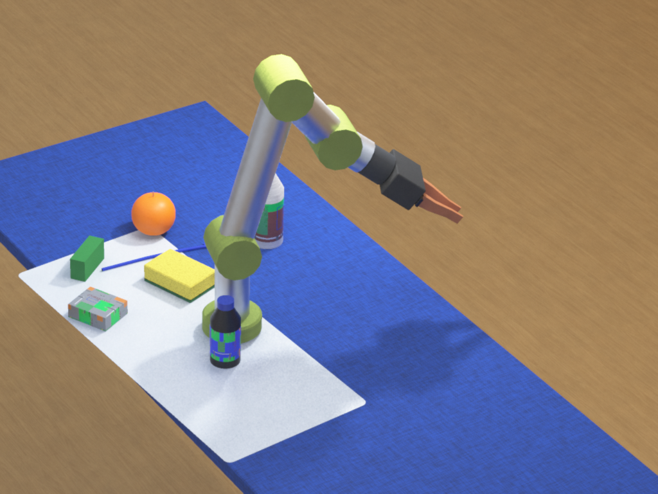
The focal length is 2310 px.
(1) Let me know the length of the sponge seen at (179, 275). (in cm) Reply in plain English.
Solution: I'd say 12 centimeters.
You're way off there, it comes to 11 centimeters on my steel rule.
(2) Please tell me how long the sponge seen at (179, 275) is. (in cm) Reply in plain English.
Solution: 11 centimeters end to end.
